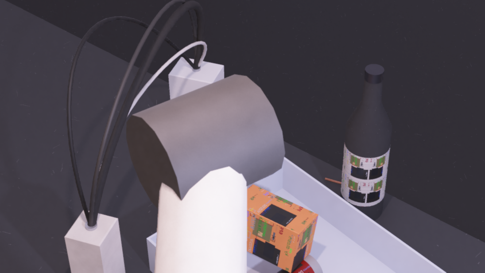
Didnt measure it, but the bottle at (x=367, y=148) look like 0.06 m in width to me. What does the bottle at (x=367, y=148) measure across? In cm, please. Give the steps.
Depth: about 146.5 cm
Edge pixels: (344, 138), (390, 144)
Size in pixels = sqrt((390 - 344)^2 + (144 - 138)^2) = 46 px
Focal length: about 890 px
Actual size = depth * size in pixels / focal length = 146.5 * 46 / 890 = 7.6 cm
